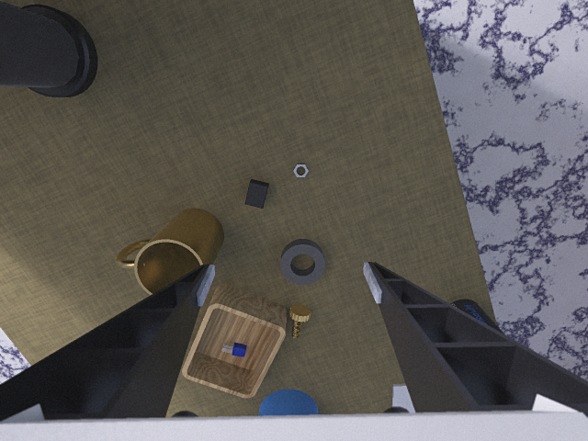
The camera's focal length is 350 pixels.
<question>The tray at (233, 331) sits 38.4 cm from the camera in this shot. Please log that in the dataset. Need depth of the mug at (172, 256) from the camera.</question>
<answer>33.6 cm from the camera.</answer>
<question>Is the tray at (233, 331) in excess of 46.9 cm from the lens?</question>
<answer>no</answer>
